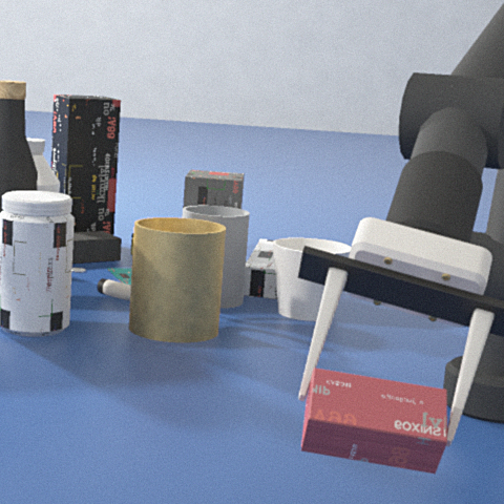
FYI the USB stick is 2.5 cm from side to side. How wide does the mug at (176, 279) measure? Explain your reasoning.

Distance from the camera ~ 104.6 cm
Edges: (131, 277), (221, 282)
Span in the image = sqrt((221 - 131)**2 + (282 - 277)**2) = 90 px
Focal length ~ 1080 px
Real span = distance from the camera * span in the image / focal length = 104.6 * 90 / 1080 = 8.7 cm
